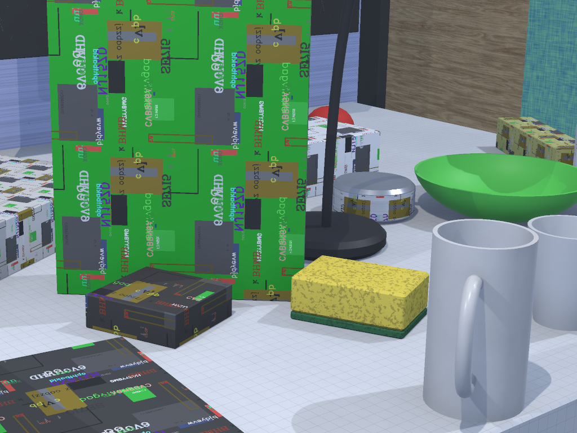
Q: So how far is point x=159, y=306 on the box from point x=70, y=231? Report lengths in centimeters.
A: Somewhere around 12.7 centimetres.
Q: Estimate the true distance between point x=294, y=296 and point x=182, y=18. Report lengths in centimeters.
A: Straight line: 22.7 centimetres.
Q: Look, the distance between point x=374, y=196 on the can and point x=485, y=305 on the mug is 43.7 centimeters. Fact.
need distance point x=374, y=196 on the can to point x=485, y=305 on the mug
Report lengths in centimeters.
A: That's given as 43.7 centimetres.
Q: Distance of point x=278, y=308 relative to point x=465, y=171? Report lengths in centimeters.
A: It comes to 42.5 centimetres.
